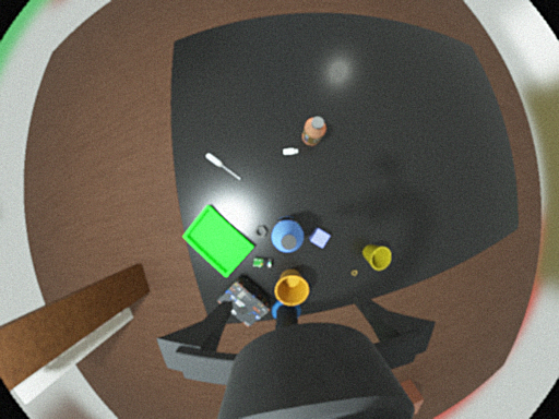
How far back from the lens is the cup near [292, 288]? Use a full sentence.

In camera coordinates, the cup near [292, 288] has a depth of 0.582 metres.

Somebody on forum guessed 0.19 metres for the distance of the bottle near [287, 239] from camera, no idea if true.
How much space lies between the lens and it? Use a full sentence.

The camera is separated from the bottle near [287, 239] by 0.38 metres.

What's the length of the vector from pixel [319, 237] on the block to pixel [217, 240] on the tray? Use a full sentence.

In the real scene, pixel [319, 237] on the block and pixel [217, 240] on the tray are separated by 0.3 metres, point to point.

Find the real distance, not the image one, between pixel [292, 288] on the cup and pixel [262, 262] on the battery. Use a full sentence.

The segment joining pixel [292, 288] on the cup and pixel [262, 262] on the battery has a length of 0.124 metres.

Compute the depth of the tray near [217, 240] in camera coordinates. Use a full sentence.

Relative to the camera, the tray near [217, 240] sits at a depth of 0.589 metres.

